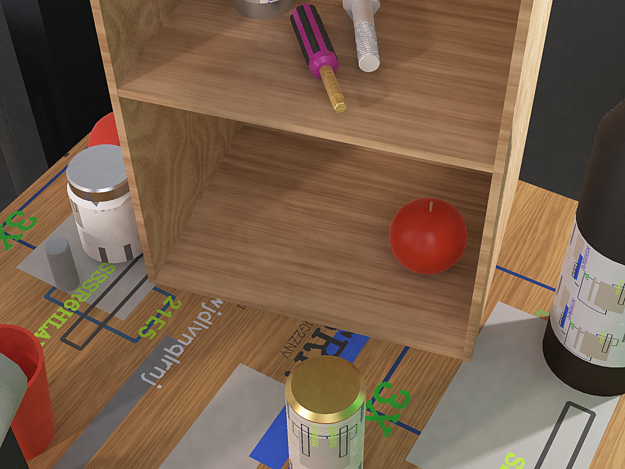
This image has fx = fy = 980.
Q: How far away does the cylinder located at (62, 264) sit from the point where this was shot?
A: ~33.2 inches
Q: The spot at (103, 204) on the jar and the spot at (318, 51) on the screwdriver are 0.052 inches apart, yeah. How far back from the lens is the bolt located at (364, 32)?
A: ~28.5 inches
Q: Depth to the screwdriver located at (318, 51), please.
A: ~27.8 inches
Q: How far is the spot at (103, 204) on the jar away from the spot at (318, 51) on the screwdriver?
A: 0.052 inches can't be right. It looks like about 9.7 inches.
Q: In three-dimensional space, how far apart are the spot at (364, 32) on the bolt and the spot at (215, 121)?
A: ~9.8 inches
